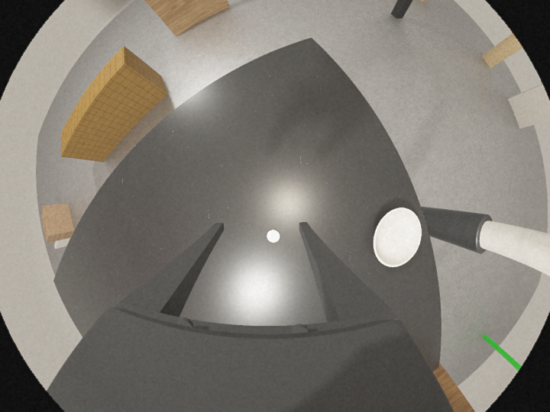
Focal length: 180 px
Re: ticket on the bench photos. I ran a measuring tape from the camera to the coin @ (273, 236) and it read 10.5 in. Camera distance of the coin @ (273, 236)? 10.5 in.
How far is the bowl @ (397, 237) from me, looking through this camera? About 9.7 in.
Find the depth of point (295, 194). About 10.3 in.
